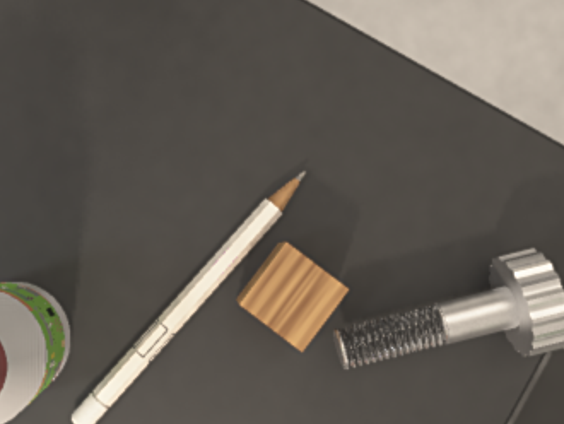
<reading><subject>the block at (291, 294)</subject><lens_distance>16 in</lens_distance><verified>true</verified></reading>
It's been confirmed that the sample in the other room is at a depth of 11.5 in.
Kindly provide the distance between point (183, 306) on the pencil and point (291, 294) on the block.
Around 2.2 in
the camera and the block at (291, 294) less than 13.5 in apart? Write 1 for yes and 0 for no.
0
